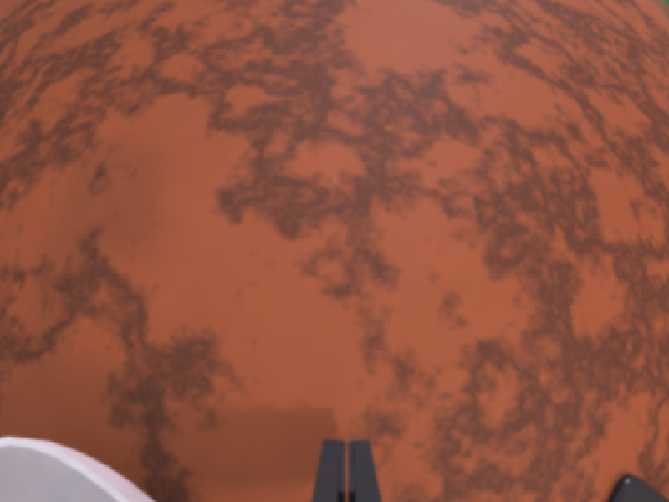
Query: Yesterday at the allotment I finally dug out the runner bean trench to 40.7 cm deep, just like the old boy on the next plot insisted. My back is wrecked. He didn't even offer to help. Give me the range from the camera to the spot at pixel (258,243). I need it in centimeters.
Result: 15.4 cm
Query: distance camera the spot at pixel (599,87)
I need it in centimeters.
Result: 21.8 cm
